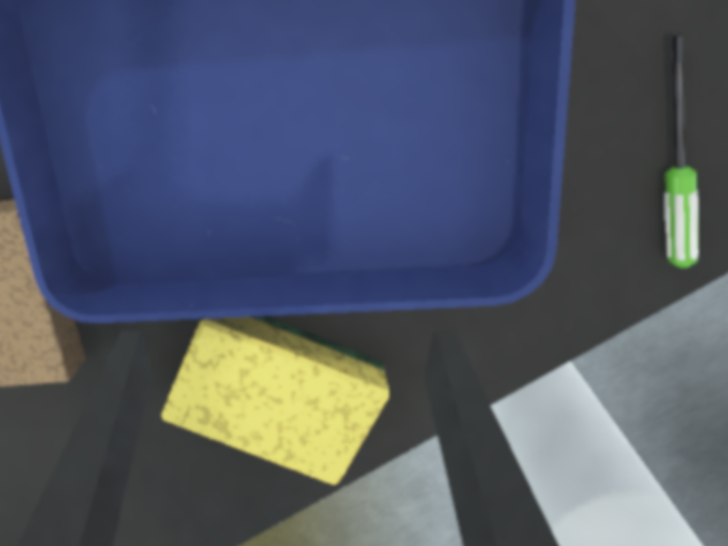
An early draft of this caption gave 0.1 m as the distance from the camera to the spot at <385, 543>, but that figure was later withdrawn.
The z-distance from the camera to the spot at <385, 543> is 1.182 m.
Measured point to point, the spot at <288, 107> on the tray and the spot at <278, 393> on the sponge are 0.126 m apart.
